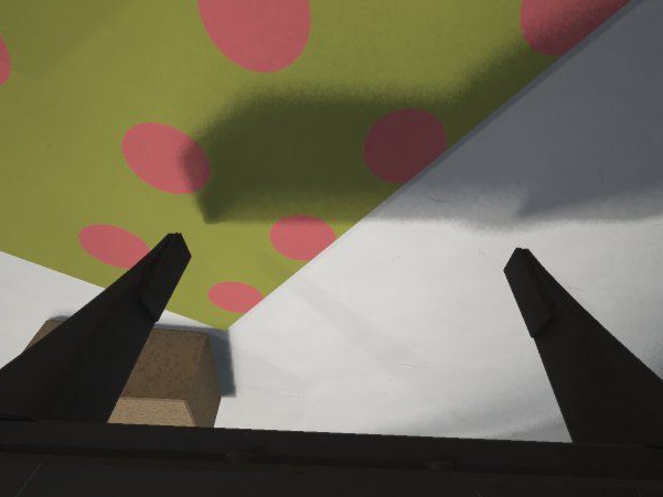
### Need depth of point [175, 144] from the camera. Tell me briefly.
The depth of point [175, 144] is 9.9 cm.

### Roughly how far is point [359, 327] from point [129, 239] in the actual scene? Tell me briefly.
The direct distance between point [359, 327] and point [129, 239] works out to 11.6 cm.

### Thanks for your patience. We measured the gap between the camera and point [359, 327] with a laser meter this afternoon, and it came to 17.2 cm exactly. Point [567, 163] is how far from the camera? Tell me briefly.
Relative to the camera, point [567, 163] sits at a depth of 9.6 cm.

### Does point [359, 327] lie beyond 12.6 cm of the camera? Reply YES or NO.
YES

